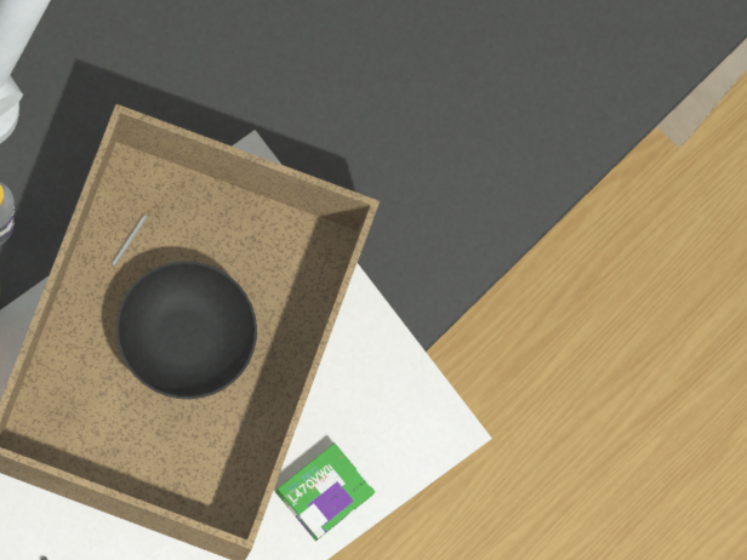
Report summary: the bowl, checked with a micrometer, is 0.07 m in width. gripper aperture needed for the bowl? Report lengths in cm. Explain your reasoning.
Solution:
Real size ≈ 7.0 cm (given)
No estimate is needed, so the answer is 7.0 cm.
